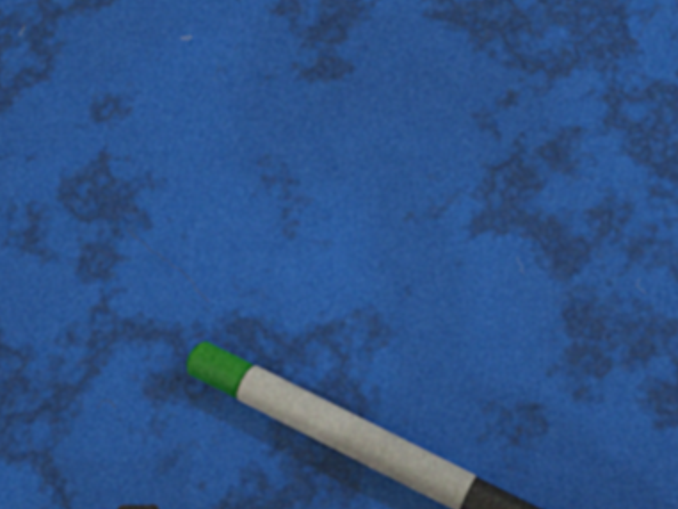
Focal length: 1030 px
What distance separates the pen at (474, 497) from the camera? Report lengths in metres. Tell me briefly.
The z-distance from the camera to the pen at (474, 497) is 0.185 m.
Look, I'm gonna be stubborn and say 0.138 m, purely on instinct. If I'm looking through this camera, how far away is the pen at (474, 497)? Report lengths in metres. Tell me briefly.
The range from the camera to the pen at (474, 497) is 0.185 m.
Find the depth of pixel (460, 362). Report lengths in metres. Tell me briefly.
The depth of pixel (460, 362) is 0.203 m.
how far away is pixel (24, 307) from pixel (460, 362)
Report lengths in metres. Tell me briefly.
From pixel (460, 362) to pixel (24, 307) it is 0.092 m.
